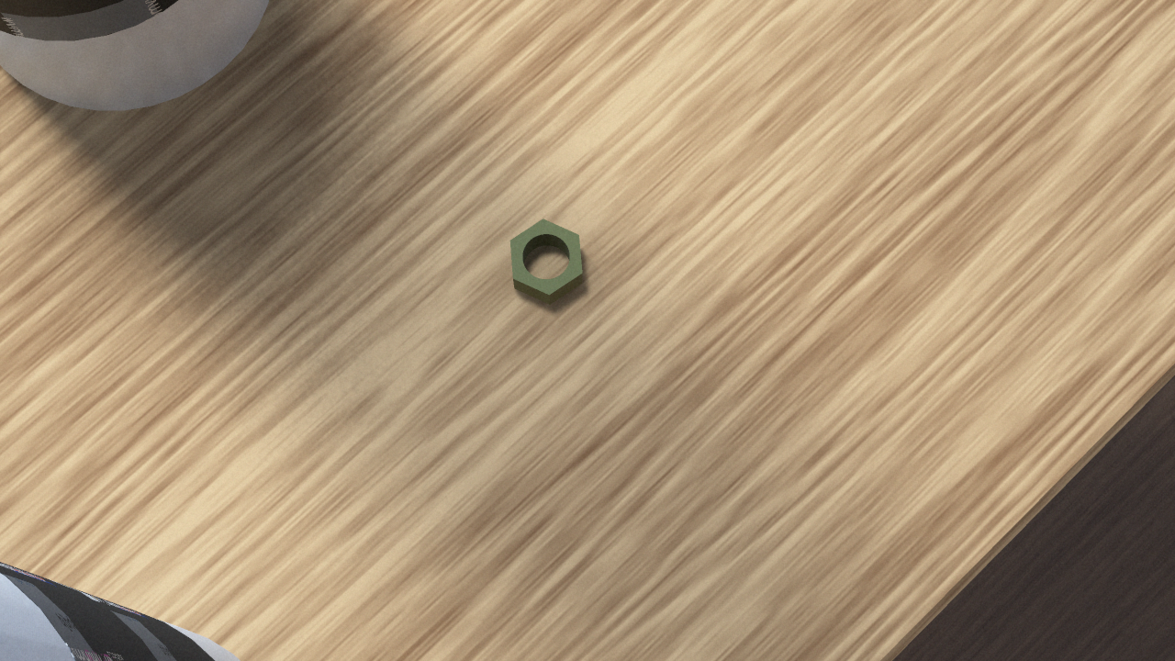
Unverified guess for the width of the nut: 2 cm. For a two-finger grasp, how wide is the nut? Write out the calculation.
Depth ~ 38.4 cm
Edge pixels: (512, 264), (580, 258)
Apparent size = sqrt((580 - 512)**2 + (264 - 258)**2) = 68 px
Focal length ~ 1670 px
Physical size = depth * apparent size / focal length = 38.4 * 68 / 1670 = 1.6 cm
